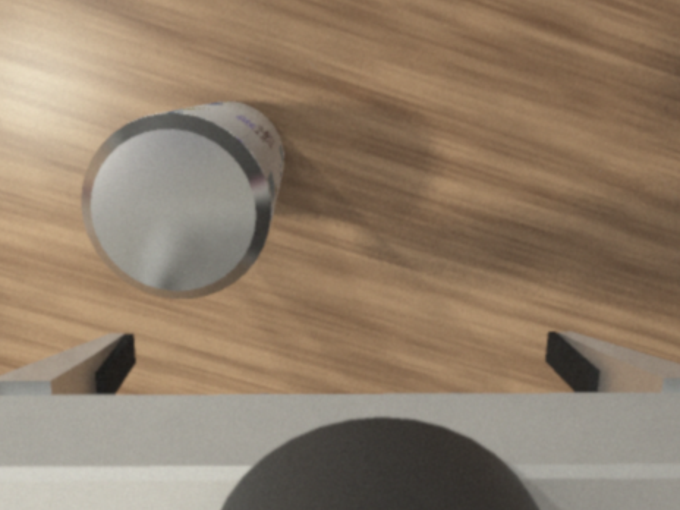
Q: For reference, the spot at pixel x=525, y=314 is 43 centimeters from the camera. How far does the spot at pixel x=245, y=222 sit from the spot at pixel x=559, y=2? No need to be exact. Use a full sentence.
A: A string stretched from the spot at pixel x=559, y=2 to the spot at pixel x=245, y=222 would measure 27 centimeters.
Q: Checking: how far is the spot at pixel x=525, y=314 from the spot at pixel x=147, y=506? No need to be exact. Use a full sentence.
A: Measured in 3D, the distance from the spot at pixel x=525, y=314 to the spot at pixel x=147, y=506 is 36 centimeters.
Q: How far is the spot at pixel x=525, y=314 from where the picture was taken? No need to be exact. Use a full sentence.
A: Relative to the camera, the spot at pixel x=525, y=314 sits at a depth of 43 centimeters.
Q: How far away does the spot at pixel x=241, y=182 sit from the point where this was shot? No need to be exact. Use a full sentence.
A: Measured from the camera, the spot at pixel x=241, y=182 is 22 centimeters away.
